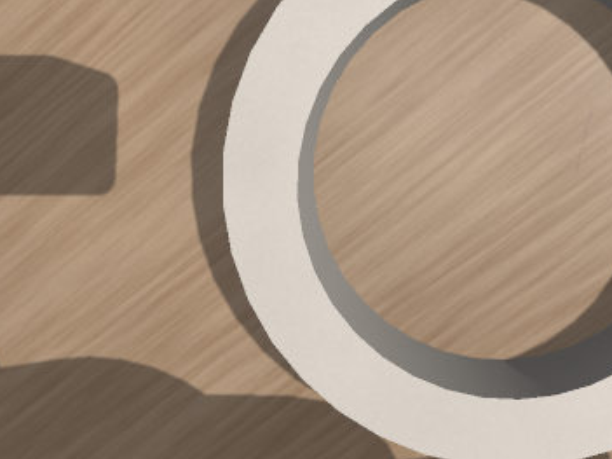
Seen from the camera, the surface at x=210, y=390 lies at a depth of 19 cm.
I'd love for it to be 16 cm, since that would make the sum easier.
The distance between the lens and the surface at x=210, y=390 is 19 cm.
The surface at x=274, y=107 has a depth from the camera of 15.5 cm.
